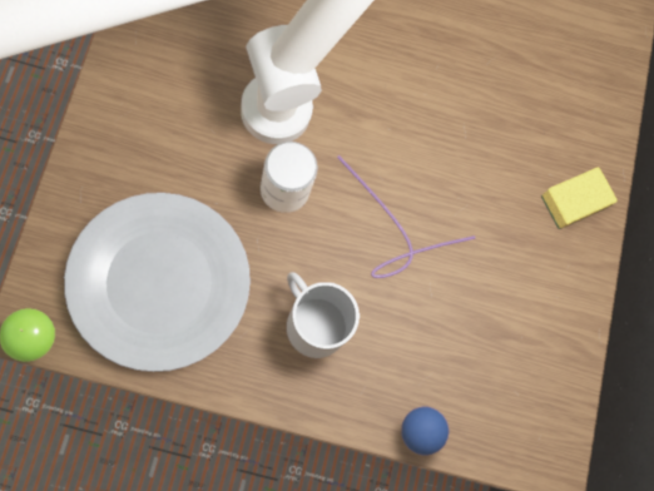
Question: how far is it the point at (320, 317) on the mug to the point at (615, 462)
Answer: around 53.2 cm

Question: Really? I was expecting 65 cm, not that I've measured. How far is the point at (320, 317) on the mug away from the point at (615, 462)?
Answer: around 53.2 cm

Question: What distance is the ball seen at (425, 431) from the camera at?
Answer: around 118.3 cm

